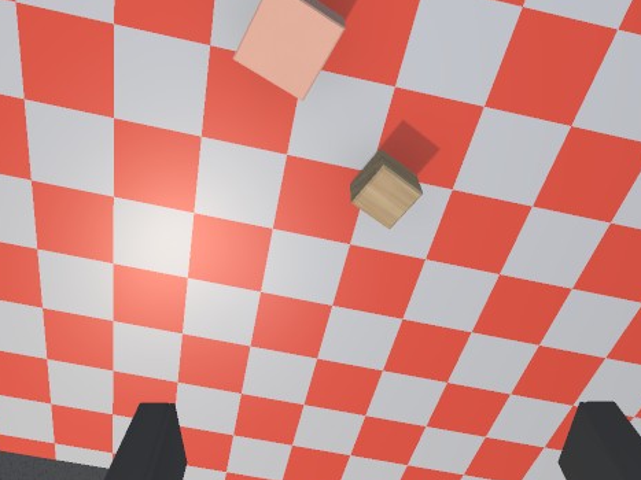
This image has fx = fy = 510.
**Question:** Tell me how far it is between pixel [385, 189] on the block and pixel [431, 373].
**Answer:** About 16.3 cm.

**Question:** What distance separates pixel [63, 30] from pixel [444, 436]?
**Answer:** About 37 cm.

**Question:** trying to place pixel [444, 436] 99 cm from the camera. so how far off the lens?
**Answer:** About 39.7 cm.

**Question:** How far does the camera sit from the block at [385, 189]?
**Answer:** About 26.7 cm.

